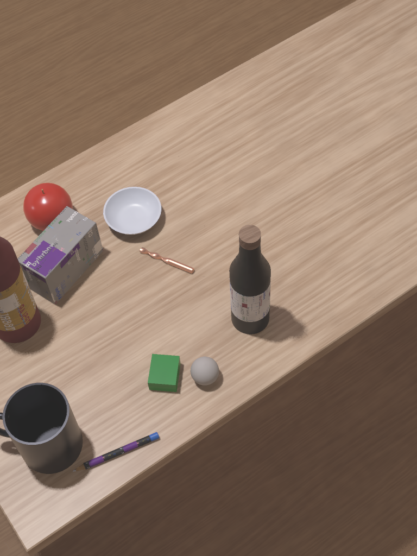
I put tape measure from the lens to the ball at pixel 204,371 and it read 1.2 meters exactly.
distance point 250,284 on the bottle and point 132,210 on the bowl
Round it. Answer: Straight line: 0.3 meters.
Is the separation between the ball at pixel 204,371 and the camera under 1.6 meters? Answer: Yes.
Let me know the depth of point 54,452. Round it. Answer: The depth is 1.1 meters.
